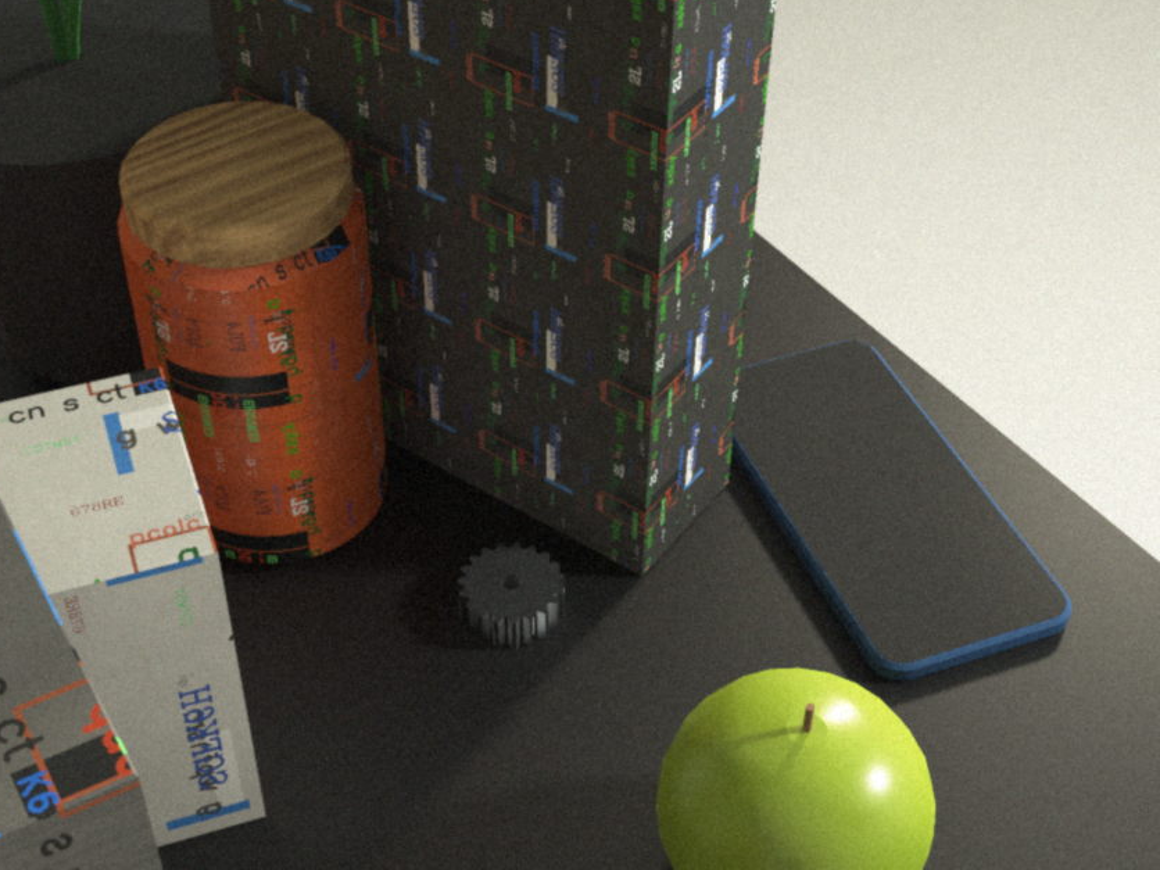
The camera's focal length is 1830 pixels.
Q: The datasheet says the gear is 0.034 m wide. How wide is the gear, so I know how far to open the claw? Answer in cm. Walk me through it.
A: Actual size ≈ 3.4 cm (from the question)
Answer: 3.4 cm
